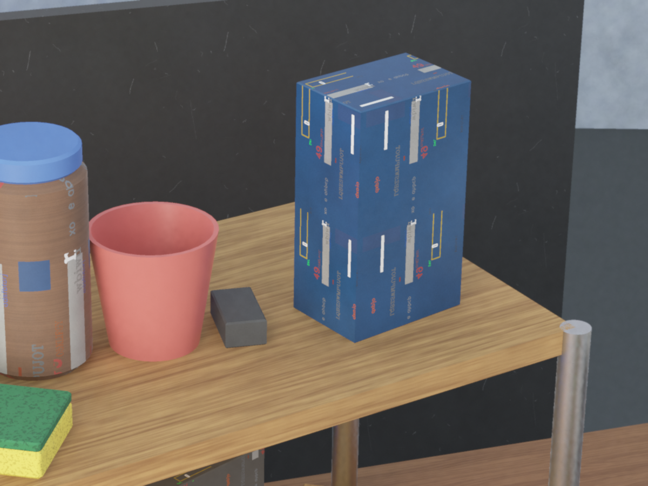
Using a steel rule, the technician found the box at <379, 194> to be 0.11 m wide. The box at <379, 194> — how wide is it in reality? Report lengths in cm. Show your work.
Real size = 11.0 cm (given)
So the width is 11.0 cm.
